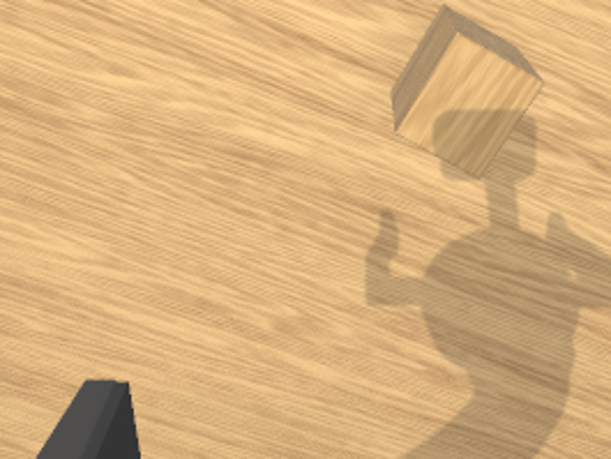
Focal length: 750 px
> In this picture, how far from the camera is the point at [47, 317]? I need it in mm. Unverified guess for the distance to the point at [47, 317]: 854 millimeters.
511
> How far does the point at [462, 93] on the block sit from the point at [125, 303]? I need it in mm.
269
